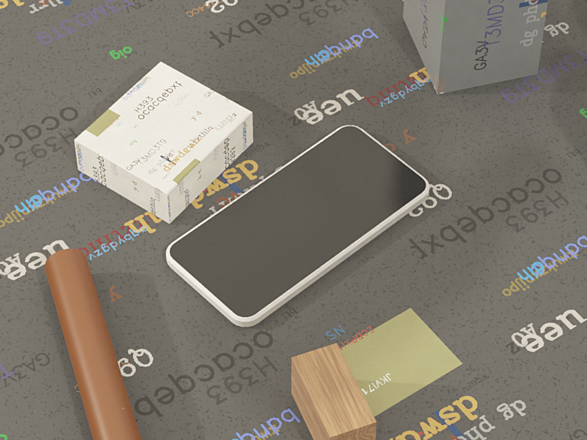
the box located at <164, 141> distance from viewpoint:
1.152 m
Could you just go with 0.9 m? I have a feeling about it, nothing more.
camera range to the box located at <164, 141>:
1.152 m
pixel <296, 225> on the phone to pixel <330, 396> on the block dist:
0.146 m
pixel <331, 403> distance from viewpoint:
1.023 m
